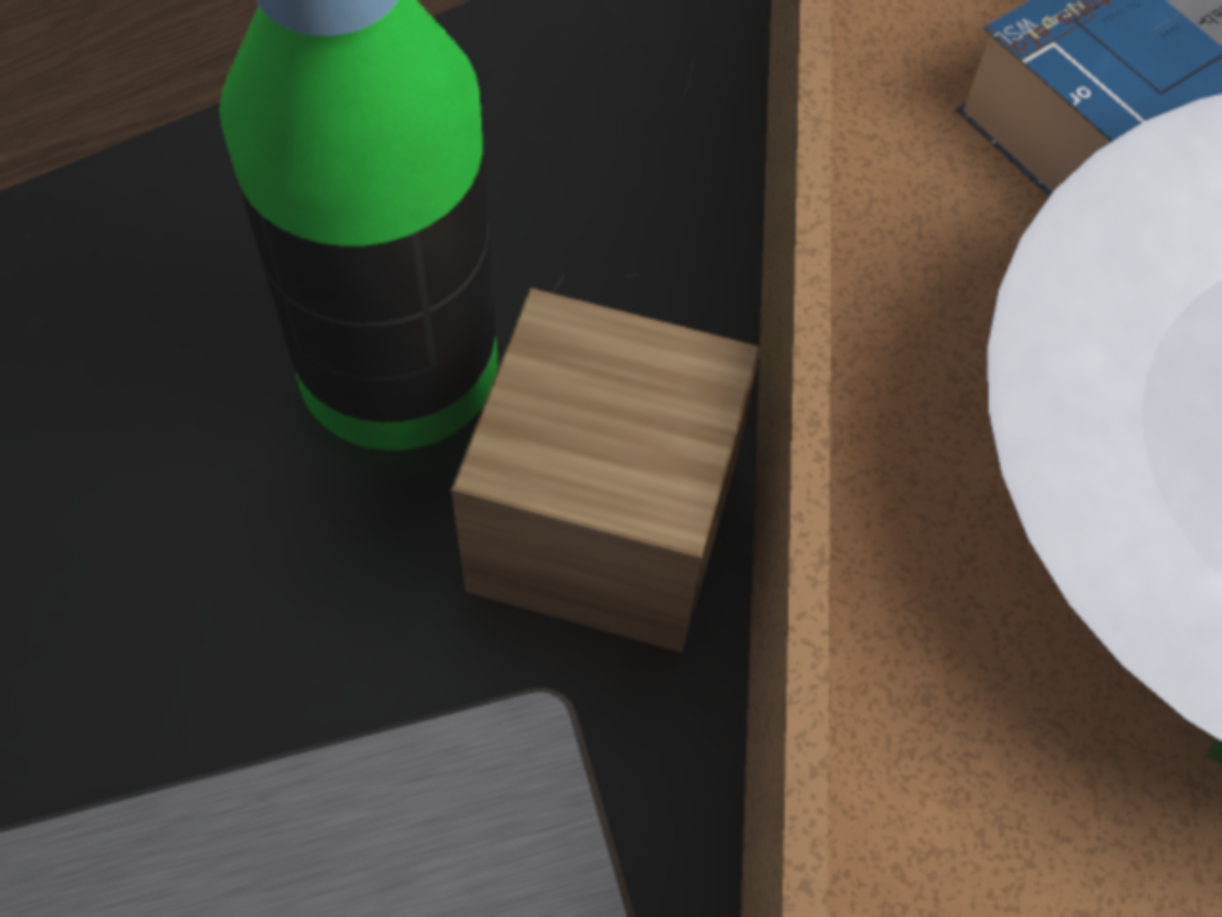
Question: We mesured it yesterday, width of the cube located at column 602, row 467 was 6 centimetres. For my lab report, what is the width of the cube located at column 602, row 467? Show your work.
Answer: Physical span = 6.0 cm (as stated)
Answer: 6.0 cm
